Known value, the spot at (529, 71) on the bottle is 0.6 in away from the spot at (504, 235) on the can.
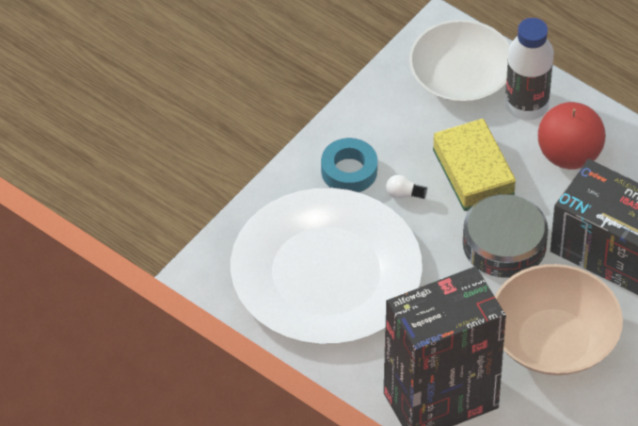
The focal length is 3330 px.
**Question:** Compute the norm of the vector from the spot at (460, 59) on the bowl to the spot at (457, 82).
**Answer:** Looks like 0.1 feet.

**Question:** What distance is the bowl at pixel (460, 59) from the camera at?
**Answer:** It's about 11.5 feet away.

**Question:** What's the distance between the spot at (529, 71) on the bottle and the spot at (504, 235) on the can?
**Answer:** I think there's been a mix-up: it looks like 0.6 feet, not 0.6 in.

